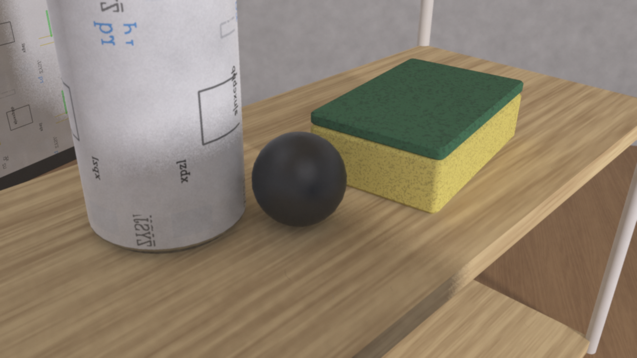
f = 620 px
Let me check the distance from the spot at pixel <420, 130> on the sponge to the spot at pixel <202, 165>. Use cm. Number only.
9.9
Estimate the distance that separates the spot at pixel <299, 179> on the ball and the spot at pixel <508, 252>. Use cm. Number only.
42.9
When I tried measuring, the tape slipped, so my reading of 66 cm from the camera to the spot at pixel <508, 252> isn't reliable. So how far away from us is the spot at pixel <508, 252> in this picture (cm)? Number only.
61.2
